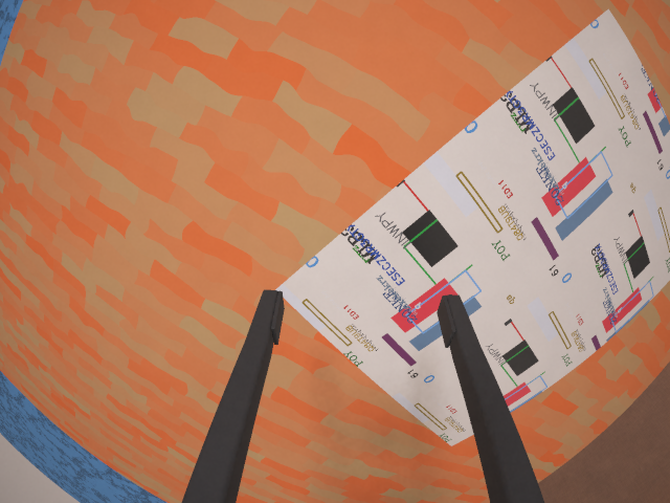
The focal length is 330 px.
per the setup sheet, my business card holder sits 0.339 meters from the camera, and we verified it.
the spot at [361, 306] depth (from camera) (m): 0.206
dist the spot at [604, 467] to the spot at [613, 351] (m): 0.425
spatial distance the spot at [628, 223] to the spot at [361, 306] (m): 0.201
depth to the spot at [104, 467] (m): 1.544
